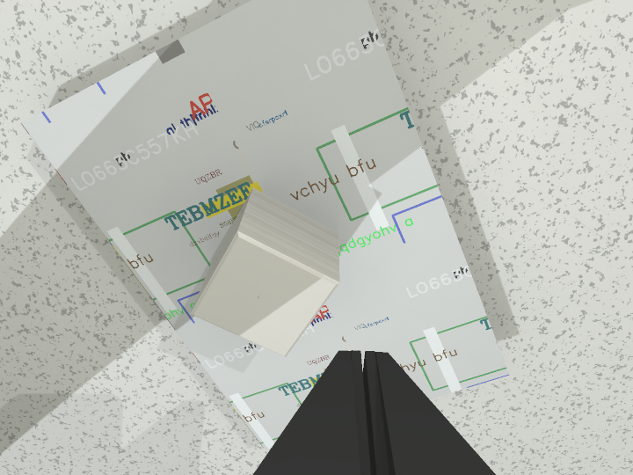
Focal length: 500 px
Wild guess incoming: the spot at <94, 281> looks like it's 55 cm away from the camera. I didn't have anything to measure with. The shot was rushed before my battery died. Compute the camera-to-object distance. around 23.7 cm
